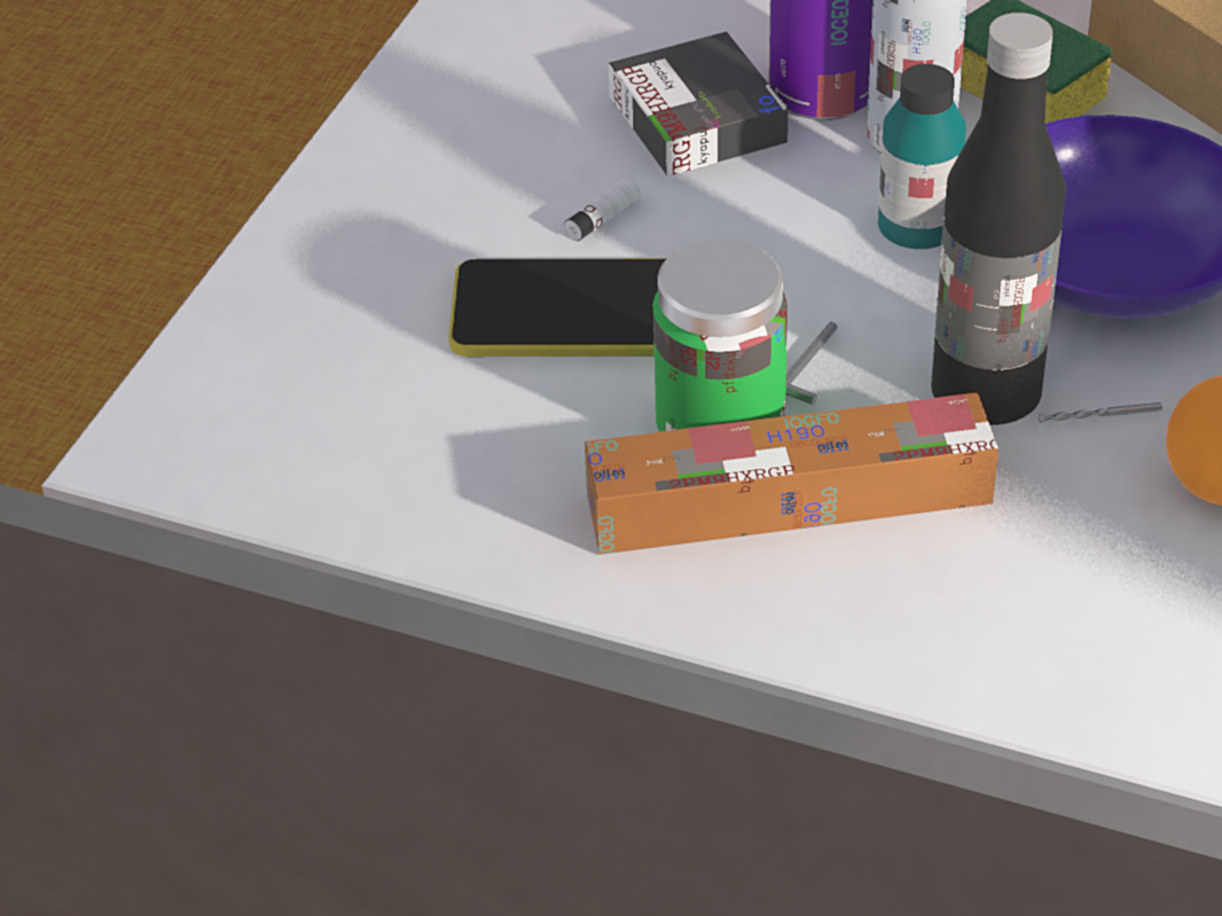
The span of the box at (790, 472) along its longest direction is 0.21 m.
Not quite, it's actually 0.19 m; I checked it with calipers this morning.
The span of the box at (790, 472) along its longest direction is 0.19 m.
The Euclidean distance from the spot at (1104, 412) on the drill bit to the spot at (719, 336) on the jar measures 0.21 m.
